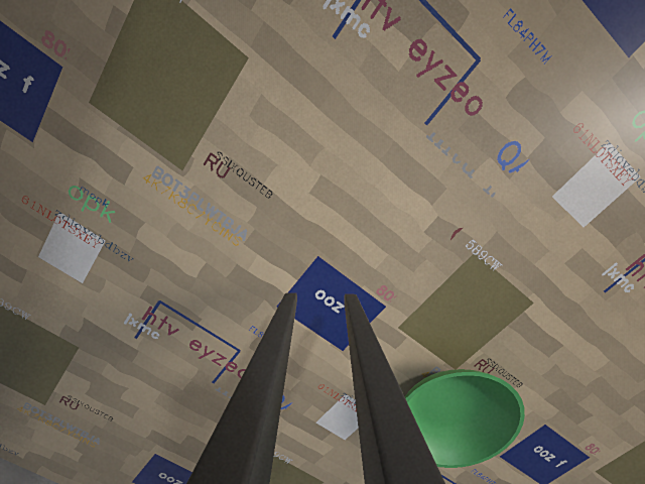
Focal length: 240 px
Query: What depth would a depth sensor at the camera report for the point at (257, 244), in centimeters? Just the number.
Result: 15.7
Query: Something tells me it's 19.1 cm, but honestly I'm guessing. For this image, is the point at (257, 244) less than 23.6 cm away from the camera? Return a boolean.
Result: True
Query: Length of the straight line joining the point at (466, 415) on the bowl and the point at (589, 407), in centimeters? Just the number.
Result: 10
